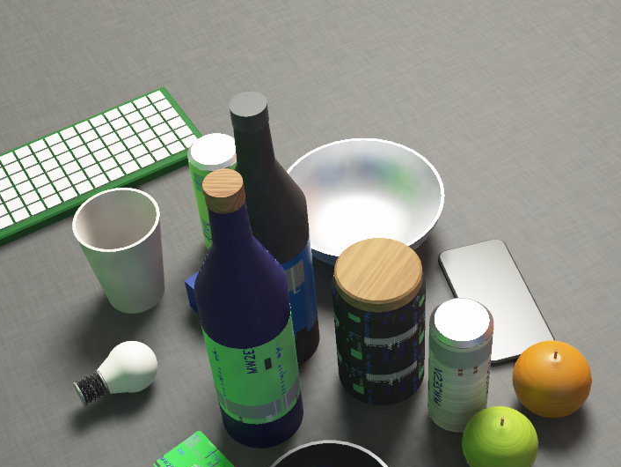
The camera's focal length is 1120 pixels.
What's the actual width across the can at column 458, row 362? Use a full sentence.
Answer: The span of the can at column 458, row 362 from edge to edge is 52 millimetres.
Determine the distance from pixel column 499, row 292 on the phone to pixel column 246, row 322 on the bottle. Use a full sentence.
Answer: A straight line from pixel column 499, row 292 on the phone to pixel column 246, row 322 on the bottle would be 329 millimetres long.
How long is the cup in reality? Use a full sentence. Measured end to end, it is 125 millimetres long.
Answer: The overall length of the cup works out to 125 millimetres.
